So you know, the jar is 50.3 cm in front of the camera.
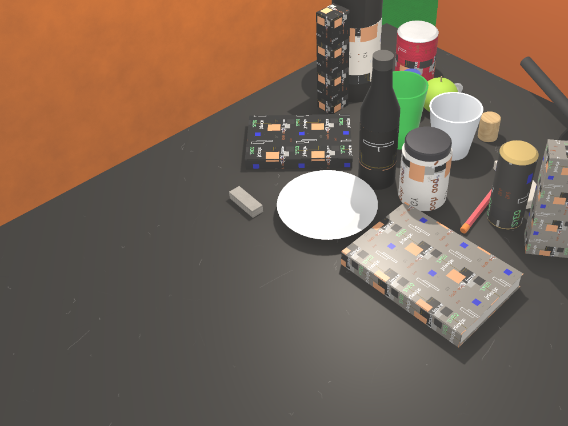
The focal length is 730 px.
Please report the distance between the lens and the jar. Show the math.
Distance ≈ 50.3 cm, as given
Answer: 50.3 cm
